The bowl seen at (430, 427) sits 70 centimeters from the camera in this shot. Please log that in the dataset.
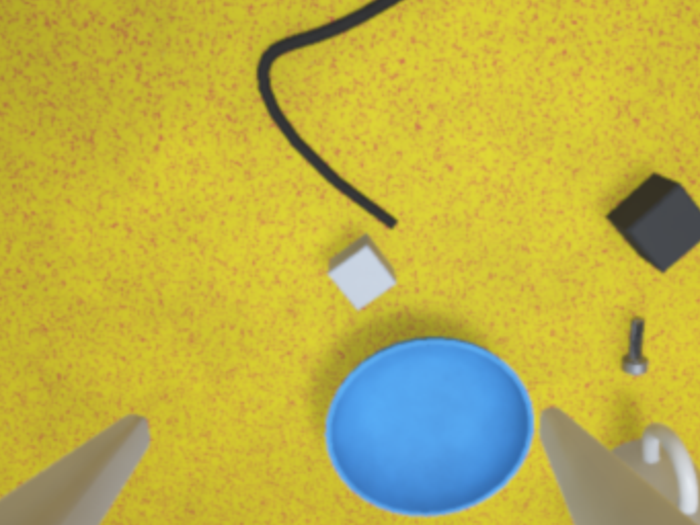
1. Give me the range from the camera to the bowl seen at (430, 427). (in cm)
The z-distance from the camera to the bowl seen at (430, 427) is 70 centimeters.
